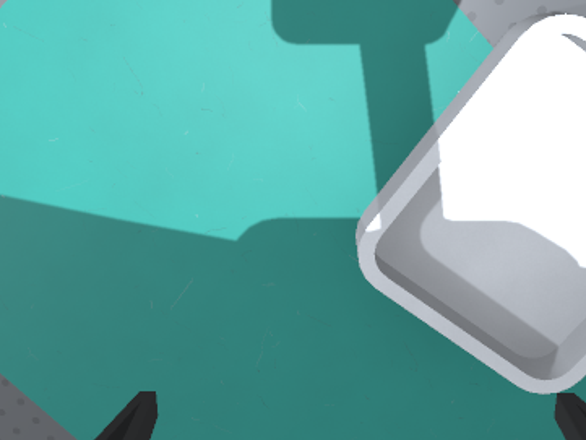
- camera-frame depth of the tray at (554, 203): 10.1 in.
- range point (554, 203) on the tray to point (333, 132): 3.6 in.
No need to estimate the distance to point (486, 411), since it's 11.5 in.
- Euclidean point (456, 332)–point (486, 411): 2.2 in.
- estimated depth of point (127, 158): 10.3 in.
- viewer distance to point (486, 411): 11.5 in.
